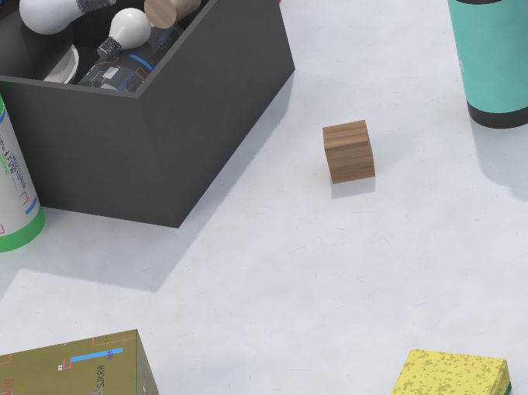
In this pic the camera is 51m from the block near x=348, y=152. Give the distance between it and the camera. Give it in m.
51m can't be right. It looks like about 1.5m.
